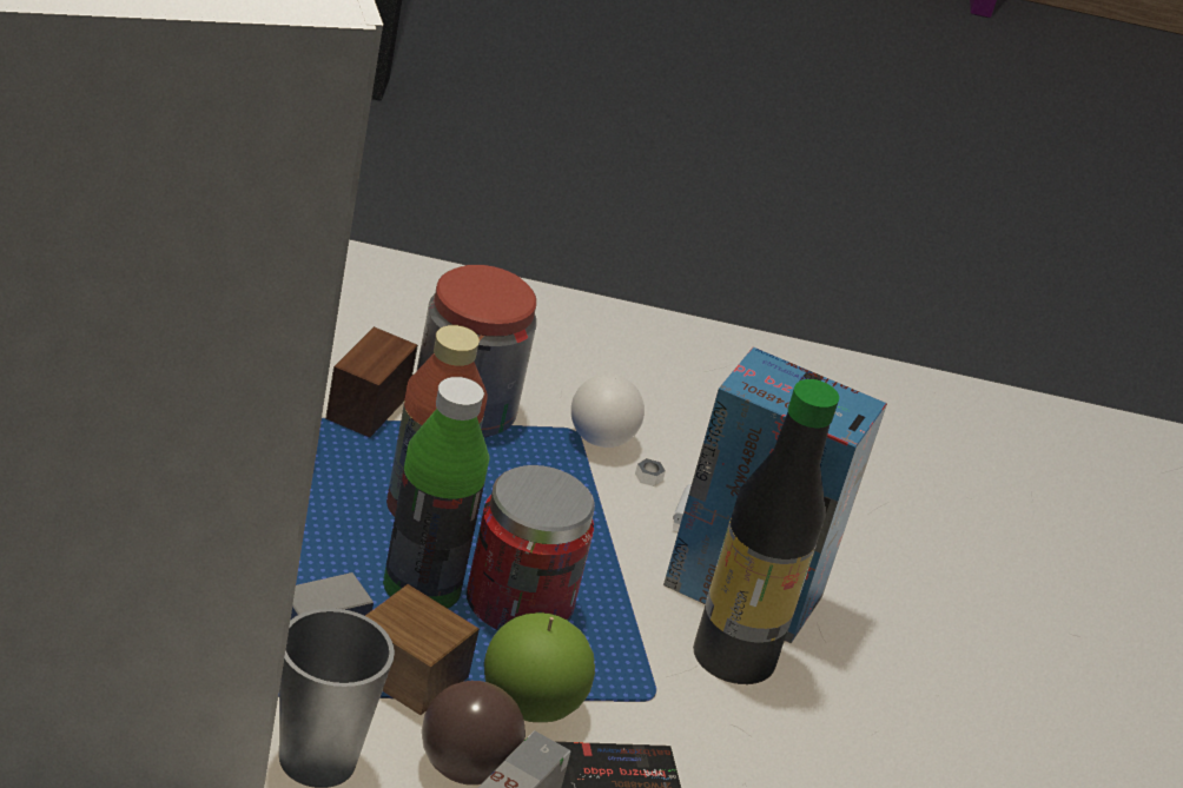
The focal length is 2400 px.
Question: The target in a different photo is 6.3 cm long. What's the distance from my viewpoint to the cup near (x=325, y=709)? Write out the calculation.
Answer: Real span ~ 11.3 cm
Edge pixels: (318, 786), (346, 611)
Span in pixels = sqrt((346 - 318)**2 + (786 - 611)**2) = 177 px
Distance = focal length * real span / span in pixels = 2400 * 11.3 / 177 = 153.2 cm
